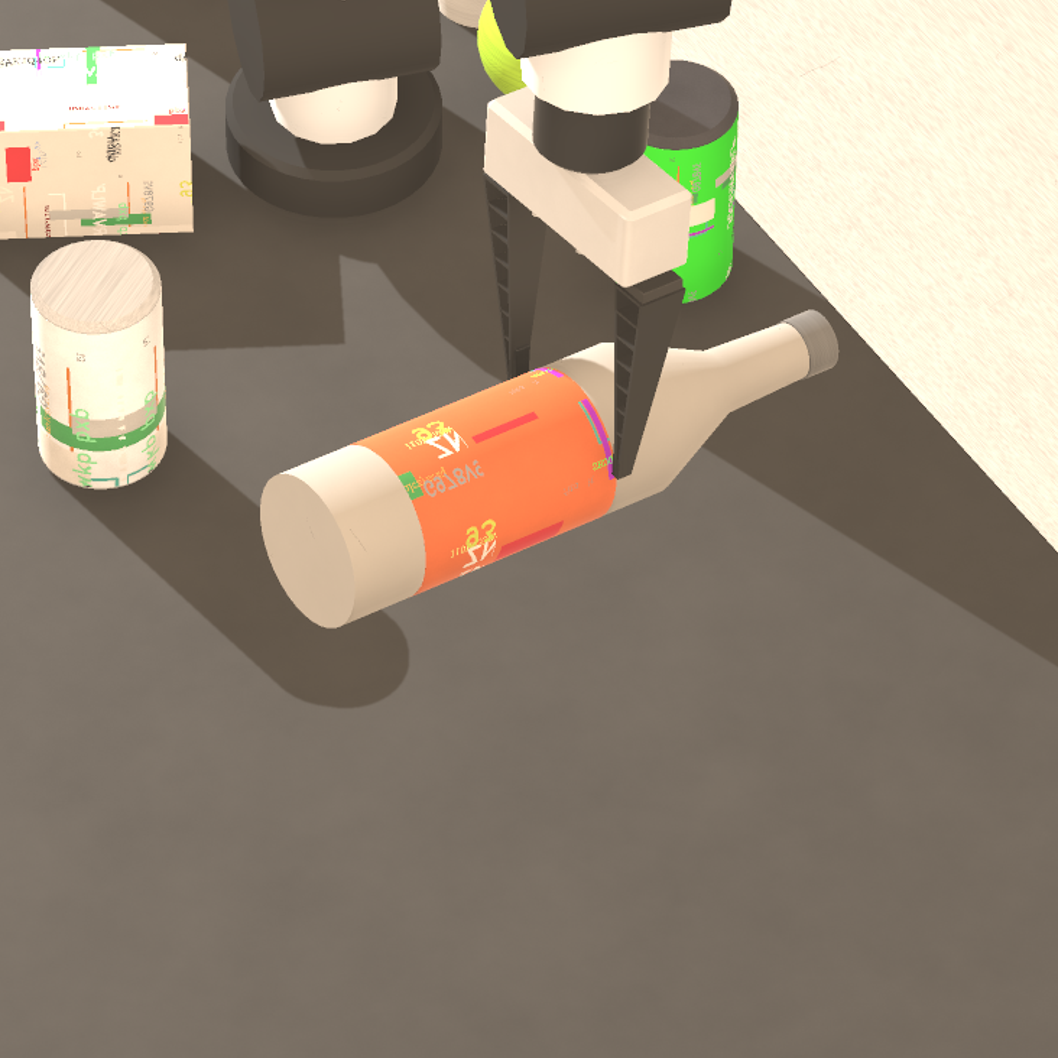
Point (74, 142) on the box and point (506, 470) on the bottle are 1.7 feet apart.
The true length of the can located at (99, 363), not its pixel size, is 0.4 feet.
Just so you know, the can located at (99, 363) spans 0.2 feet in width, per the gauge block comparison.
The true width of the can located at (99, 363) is 0.2 feet.
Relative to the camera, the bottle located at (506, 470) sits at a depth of 10.7 feet.
